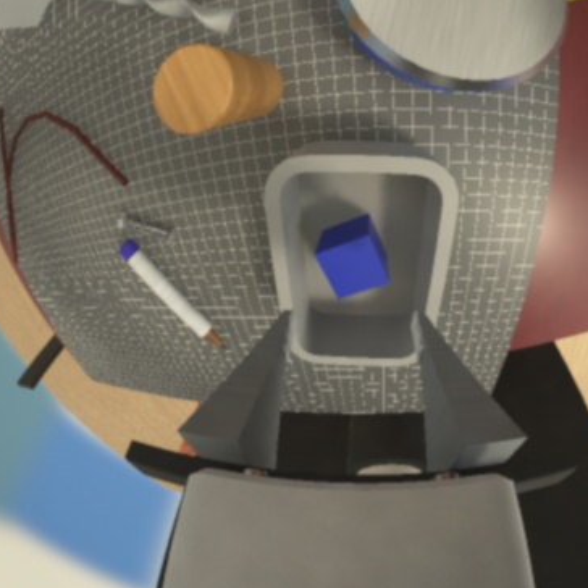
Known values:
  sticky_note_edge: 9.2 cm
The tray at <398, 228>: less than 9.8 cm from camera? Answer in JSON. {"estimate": false}
